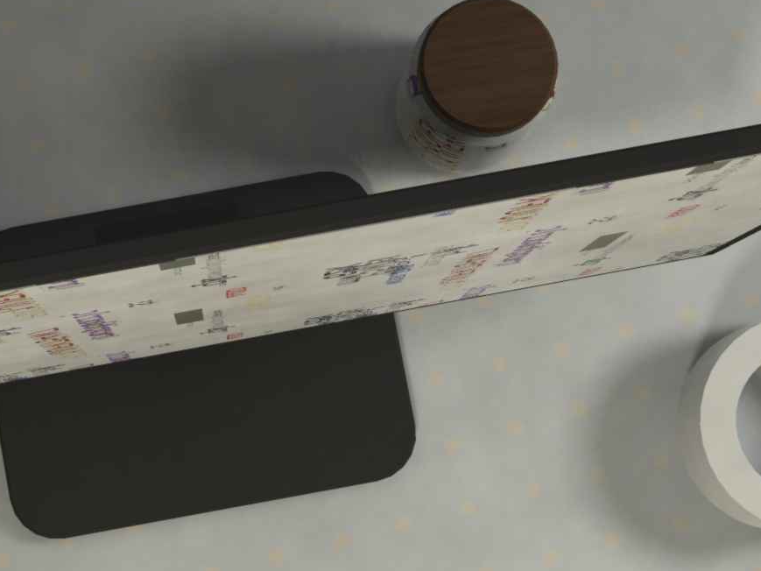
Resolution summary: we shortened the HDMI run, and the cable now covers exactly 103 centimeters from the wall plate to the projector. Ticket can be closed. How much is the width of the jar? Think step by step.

Distance from the camera ≈ 86.1 cm
Edge pixels: (410, 57), (544, 114)
Span in the image = sqrt((544 - 410)^2 + (114 - 57)^2) = 146 px
Focal length ≈ 1740 px
Physical span = distance from the camera * span in the image / focal length = 86.1 * 146 / 1740 = 7.2 cm
